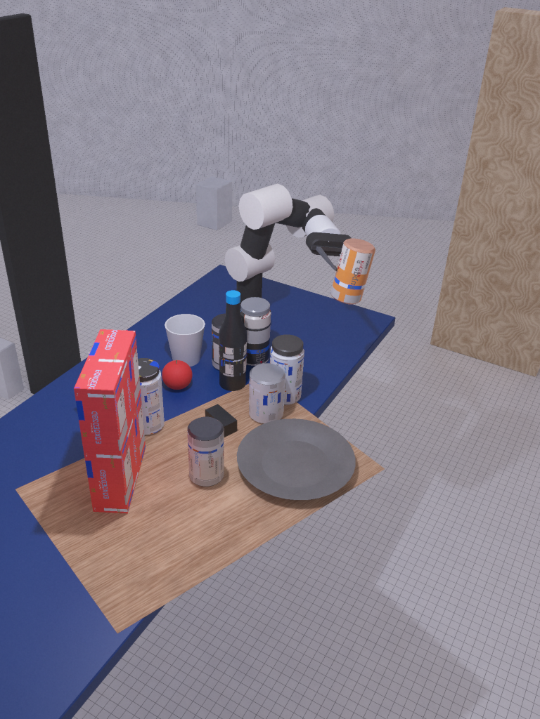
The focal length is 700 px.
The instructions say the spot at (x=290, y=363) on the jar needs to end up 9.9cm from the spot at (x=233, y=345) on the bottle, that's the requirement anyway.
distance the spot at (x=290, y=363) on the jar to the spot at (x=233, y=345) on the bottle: 13.1cm
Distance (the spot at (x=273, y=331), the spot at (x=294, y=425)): 38.6cm
